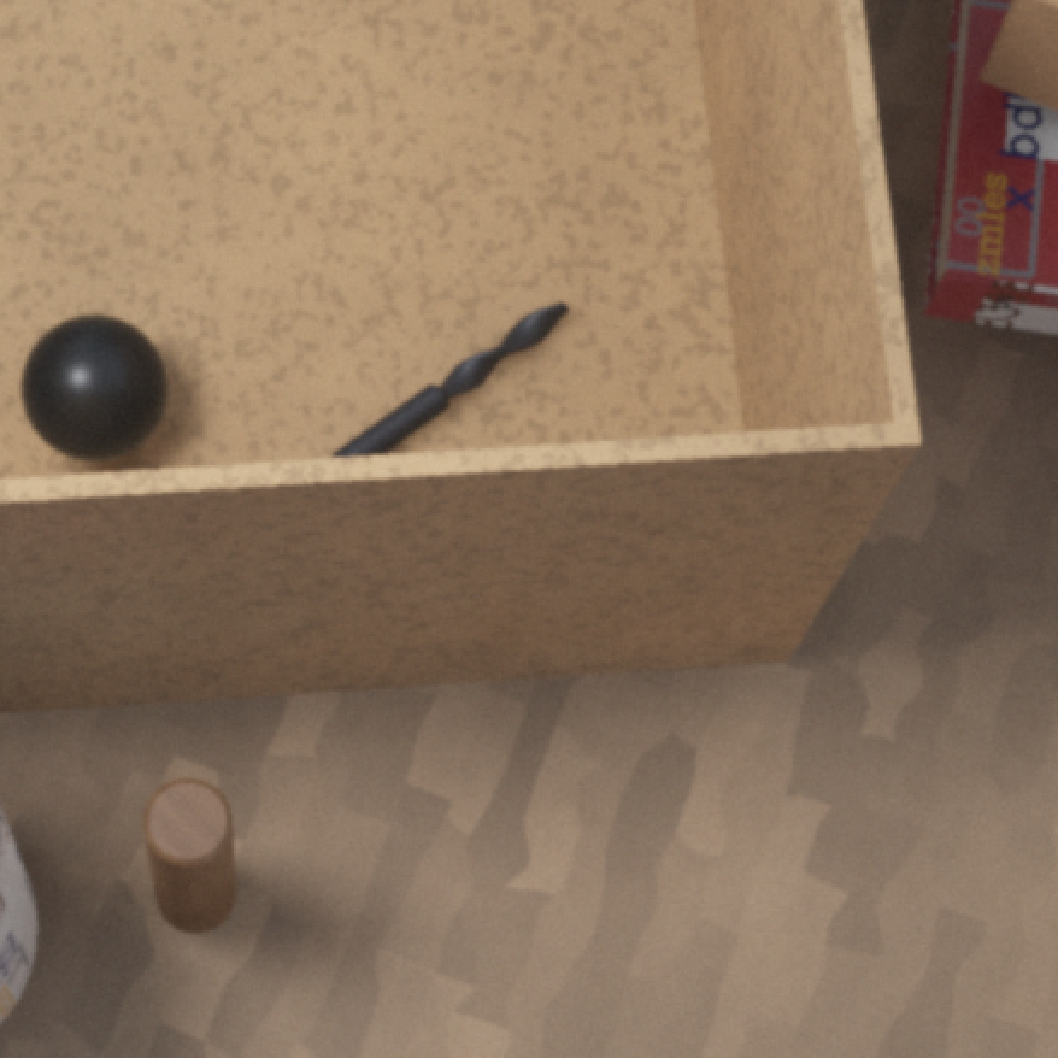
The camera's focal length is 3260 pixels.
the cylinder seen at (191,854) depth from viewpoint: 689 millimeters
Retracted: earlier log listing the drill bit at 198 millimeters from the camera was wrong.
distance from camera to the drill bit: 803 millimeters
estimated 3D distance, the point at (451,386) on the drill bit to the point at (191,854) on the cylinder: 165 millimeters
